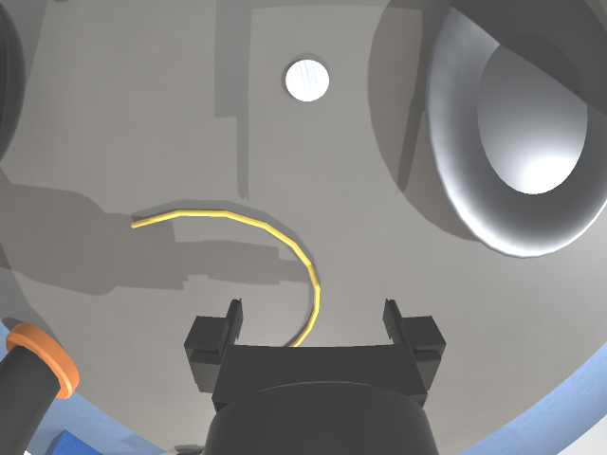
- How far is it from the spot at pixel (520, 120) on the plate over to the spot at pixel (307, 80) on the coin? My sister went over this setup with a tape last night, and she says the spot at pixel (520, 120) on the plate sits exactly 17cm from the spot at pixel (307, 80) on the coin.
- 17cm
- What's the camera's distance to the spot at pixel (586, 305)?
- Approx. 28.1cm
